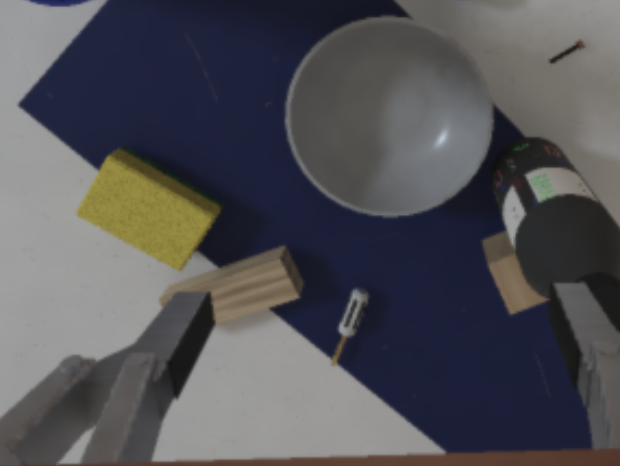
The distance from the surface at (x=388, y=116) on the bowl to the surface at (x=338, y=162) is 4.9cm.
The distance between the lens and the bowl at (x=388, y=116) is 43.3cm.
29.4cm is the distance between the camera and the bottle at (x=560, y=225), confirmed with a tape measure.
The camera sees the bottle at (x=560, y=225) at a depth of 29.4cm.
